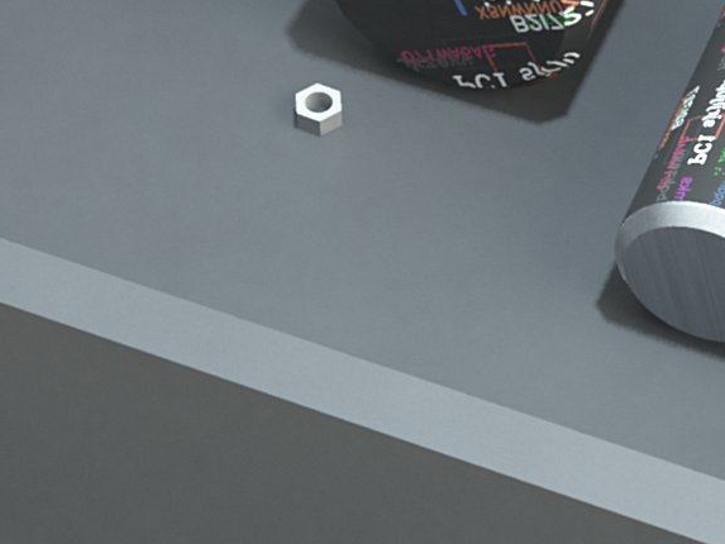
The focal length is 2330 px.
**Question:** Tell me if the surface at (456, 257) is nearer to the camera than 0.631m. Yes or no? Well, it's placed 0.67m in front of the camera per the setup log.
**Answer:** no

